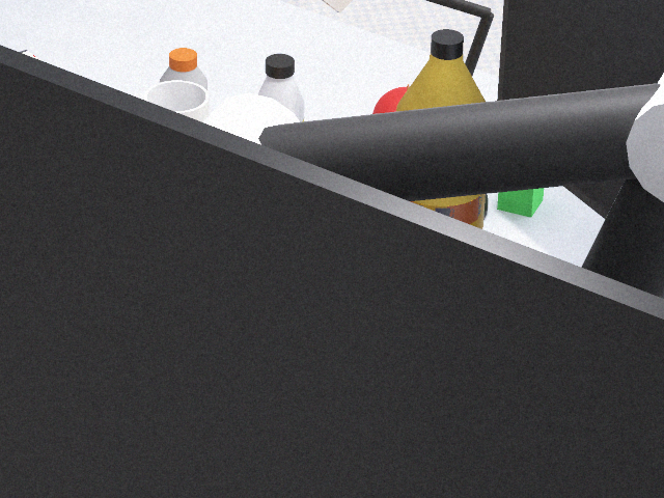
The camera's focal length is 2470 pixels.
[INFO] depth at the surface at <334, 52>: 2.87 metres.
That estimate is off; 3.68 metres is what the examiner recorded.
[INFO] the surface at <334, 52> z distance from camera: 3.68 metres.
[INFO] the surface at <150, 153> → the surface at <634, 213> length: 0.5 metres.
